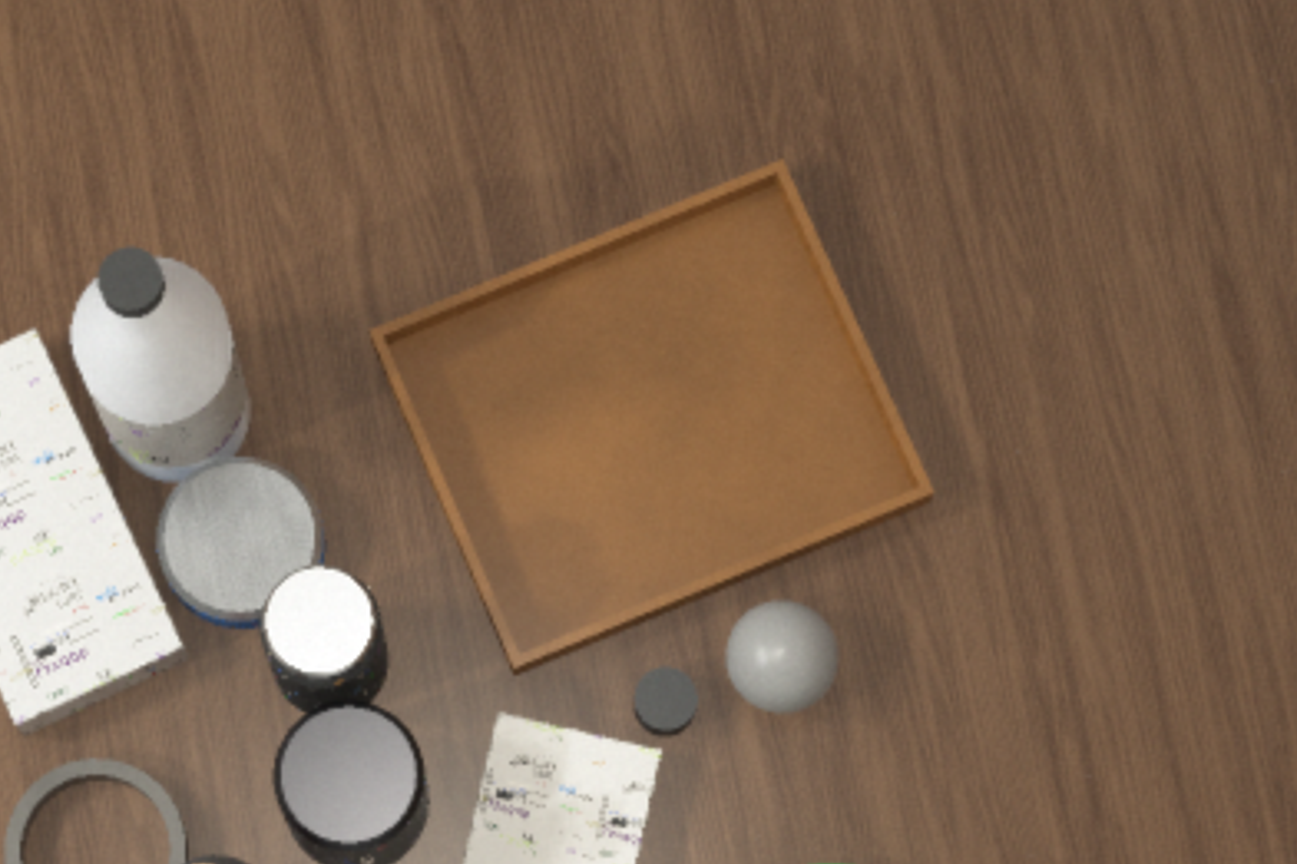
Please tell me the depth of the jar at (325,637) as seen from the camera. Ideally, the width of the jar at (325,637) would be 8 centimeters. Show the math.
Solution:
True size: about 5.6 cm
Edge pixels: (267, 647), (380, 625)
Size in pixels = sqrt((380 - 267)^2 + (647 - 625)^2) = 115 px
Focal length: about 4860 px
Distance from the camera = focal length * true size / size in pixels = 4860 * 5.6 / 115 = 236.7 cm
